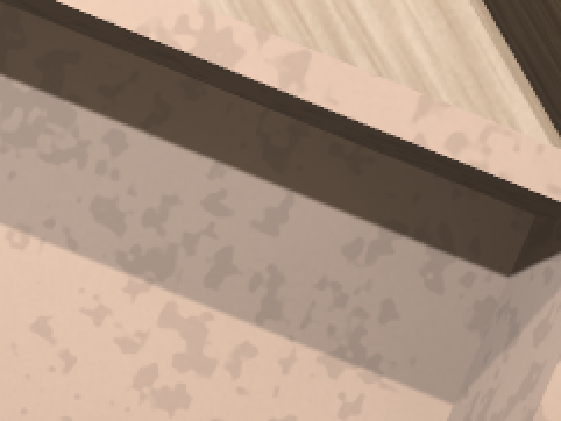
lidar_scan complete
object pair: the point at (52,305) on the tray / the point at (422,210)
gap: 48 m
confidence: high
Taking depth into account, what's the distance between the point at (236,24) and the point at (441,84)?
39 millimeters
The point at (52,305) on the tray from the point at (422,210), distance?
I think there's been a mix-up: it looks like 48 millimeters, not 48 m.
